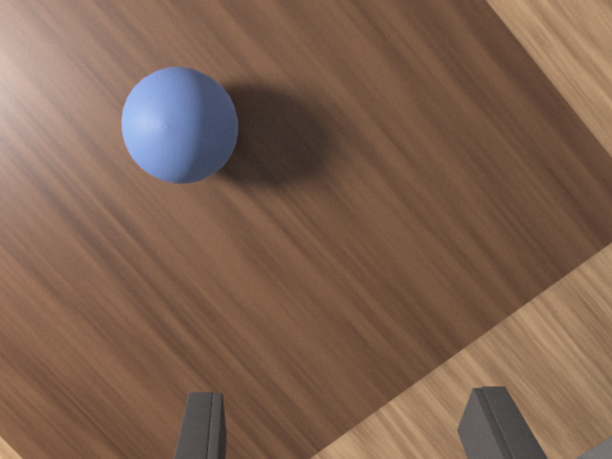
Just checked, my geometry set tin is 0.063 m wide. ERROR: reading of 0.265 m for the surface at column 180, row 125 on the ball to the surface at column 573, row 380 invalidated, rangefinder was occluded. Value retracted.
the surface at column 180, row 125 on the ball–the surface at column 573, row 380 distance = 0.196 m.
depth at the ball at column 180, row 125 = 0.162 m.
